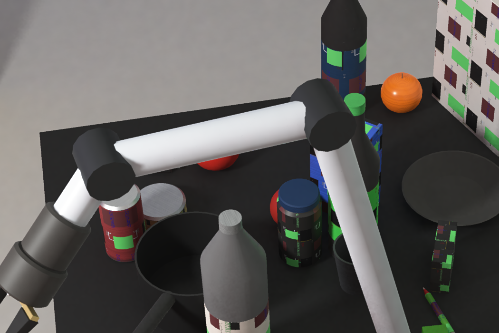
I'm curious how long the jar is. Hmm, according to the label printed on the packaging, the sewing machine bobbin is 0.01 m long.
Looks like 0.14 m.

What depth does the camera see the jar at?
Looks like 2.02 m.

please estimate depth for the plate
Around 2.2 m.

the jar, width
I'd put it at 0.07 m.

